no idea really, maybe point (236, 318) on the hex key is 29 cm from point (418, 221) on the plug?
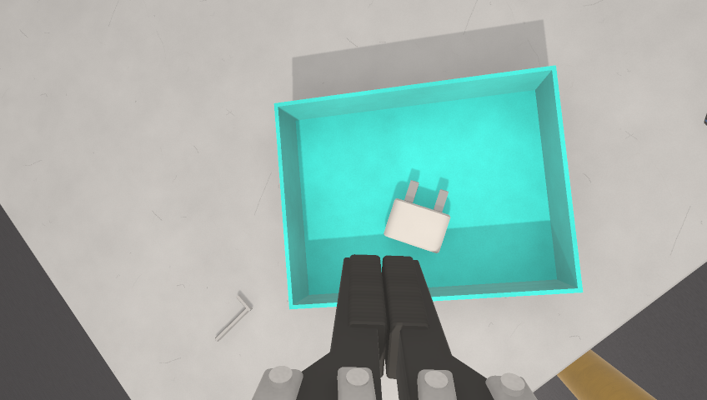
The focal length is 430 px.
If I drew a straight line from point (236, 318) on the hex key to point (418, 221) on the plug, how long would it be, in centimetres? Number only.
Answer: 16.2
